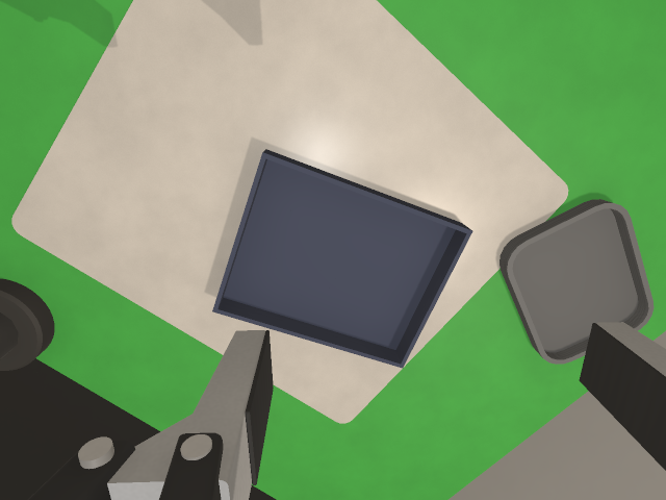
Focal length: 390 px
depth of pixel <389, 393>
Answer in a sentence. That's 438 mm.
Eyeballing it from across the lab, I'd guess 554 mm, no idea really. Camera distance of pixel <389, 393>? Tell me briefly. 438 mm or so.
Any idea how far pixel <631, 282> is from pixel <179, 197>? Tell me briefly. About 452 mm, straight-line.
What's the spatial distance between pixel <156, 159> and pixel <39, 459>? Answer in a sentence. The distance is about 1670 mm.
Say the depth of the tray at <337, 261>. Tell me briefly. Depth: 377 mm.
